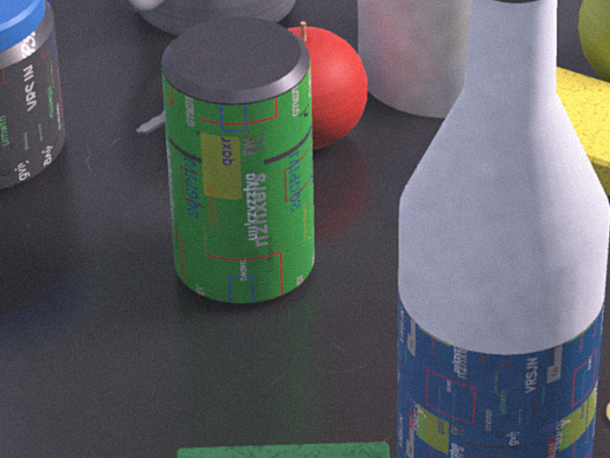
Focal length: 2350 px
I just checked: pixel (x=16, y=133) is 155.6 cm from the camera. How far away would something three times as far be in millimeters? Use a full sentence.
Going by the figure you gave, it's 4668 millimetres.
